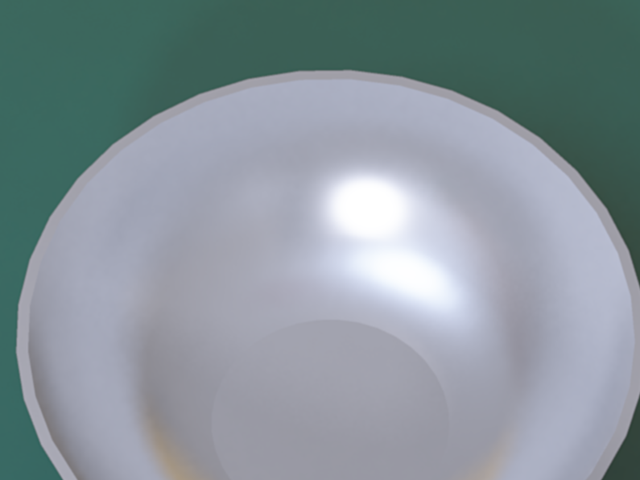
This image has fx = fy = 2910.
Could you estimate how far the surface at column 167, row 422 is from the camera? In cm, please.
80
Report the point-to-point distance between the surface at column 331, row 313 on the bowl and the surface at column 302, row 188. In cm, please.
4
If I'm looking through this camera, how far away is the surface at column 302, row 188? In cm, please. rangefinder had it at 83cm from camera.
83
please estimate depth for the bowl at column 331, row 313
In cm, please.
83
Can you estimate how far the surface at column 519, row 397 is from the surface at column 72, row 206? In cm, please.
13
